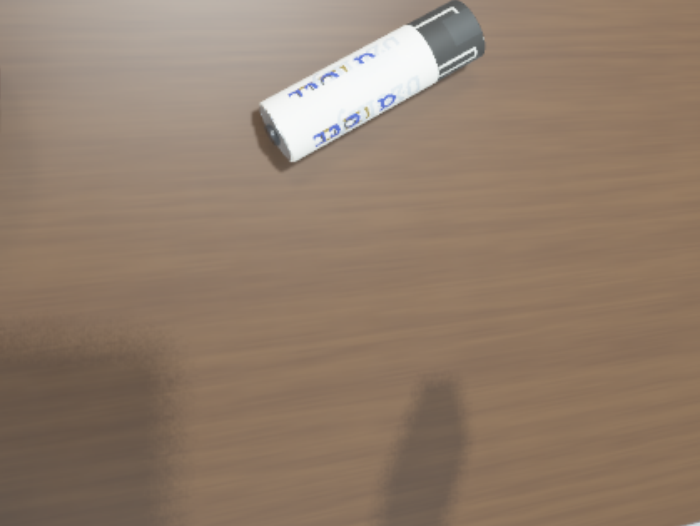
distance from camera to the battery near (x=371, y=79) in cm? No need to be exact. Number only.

17

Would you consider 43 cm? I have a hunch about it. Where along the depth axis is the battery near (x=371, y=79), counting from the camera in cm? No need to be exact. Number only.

17

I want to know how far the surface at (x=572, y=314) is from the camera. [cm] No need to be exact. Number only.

21

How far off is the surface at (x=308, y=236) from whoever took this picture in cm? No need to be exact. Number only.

18

